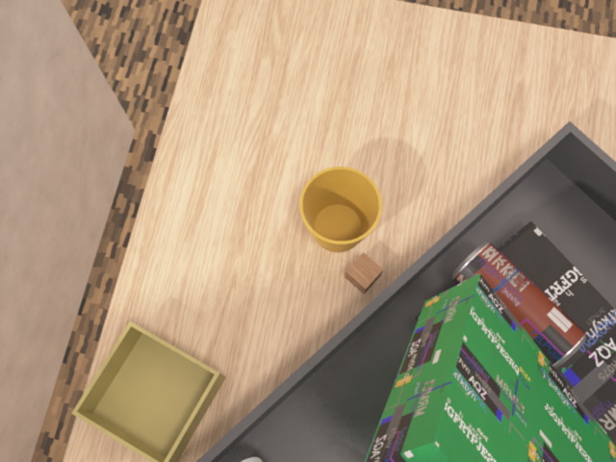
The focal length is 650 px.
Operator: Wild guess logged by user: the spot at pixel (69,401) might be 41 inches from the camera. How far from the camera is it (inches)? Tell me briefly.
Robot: The z-distance from the camera to the spot at pixel (69,401) is 50.2 inches.
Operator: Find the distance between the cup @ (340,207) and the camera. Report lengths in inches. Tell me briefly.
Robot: The depth of the cup @ (340,207) is 29.4 inches.
